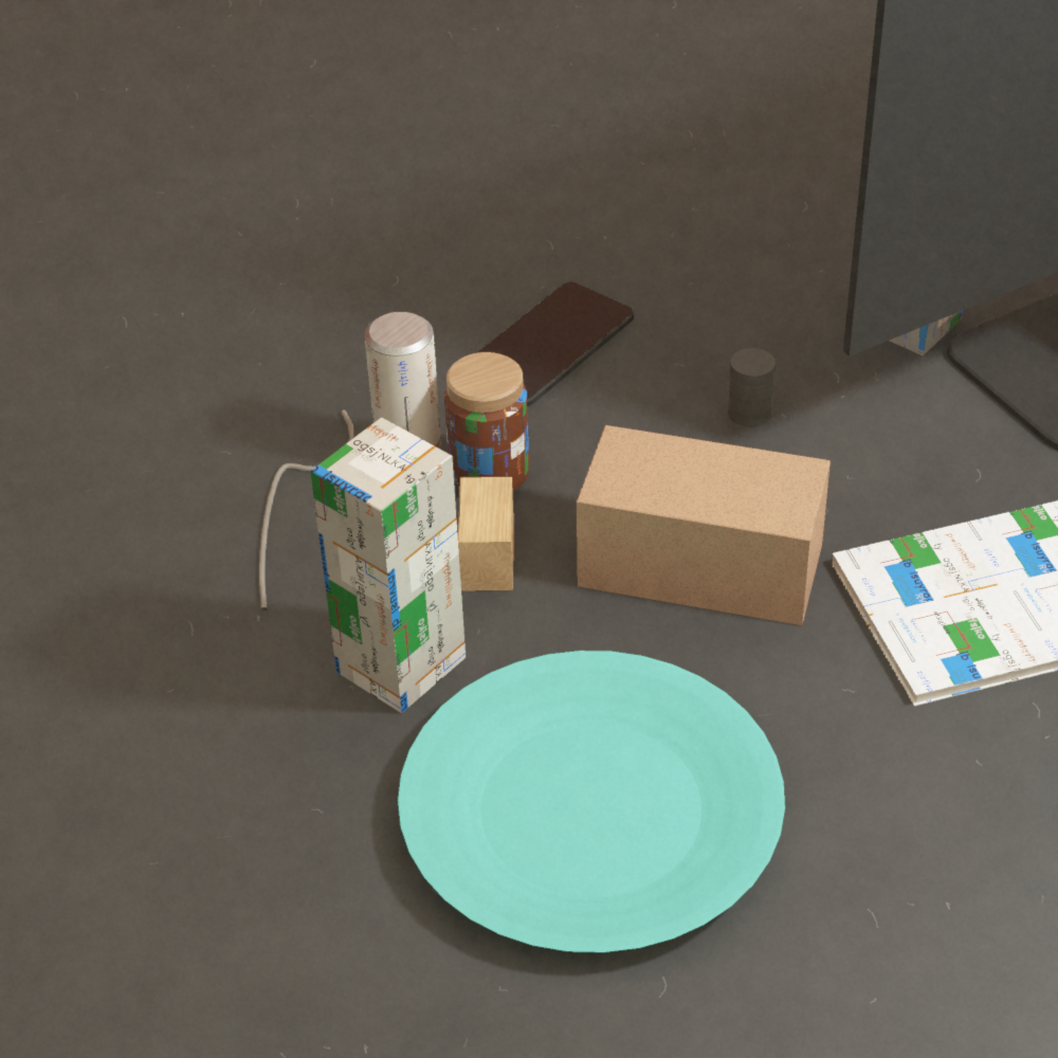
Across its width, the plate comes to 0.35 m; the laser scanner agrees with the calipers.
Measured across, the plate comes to 0.35 m.
